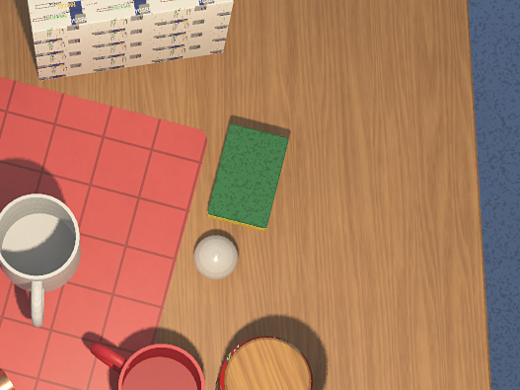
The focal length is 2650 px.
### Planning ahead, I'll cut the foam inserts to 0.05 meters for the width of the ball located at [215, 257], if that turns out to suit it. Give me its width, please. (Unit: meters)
0.04

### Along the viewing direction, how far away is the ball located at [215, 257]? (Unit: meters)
2.36

